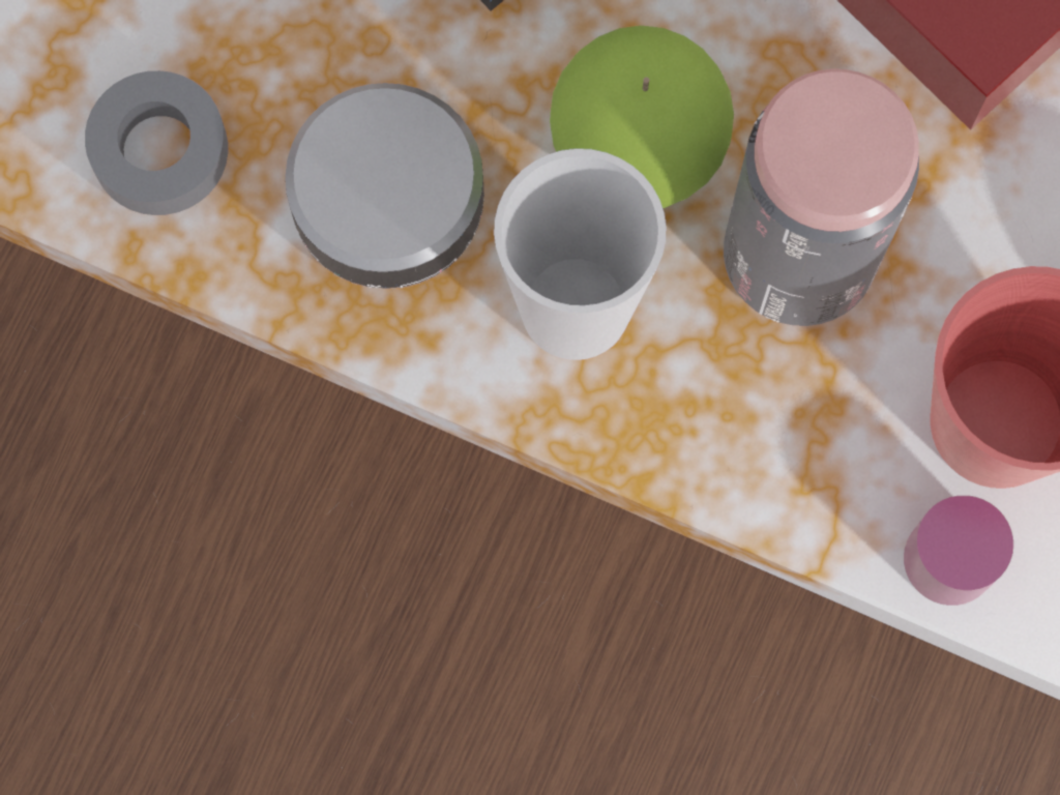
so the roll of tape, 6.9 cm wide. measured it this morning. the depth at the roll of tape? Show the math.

Real size ≈ 6.9 cm (your figure)
Endpoints: (93, 168), (220, 117)
Apparent size = sqrt((220 - 93)^2 + (168 - 117)^2) = 137 px
Focal length ≈ 2580 px
Distance = focal length * real size / apparent size = 2580 * 6.9 / 137 = 129.9 cm
